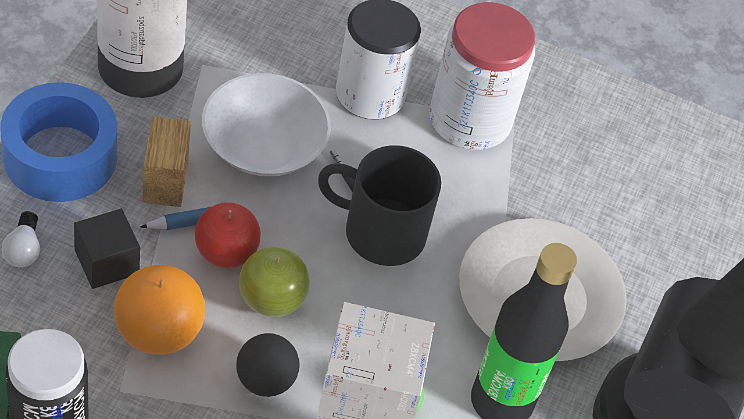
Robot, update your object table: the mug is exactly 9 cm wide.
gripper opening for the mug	9 cm
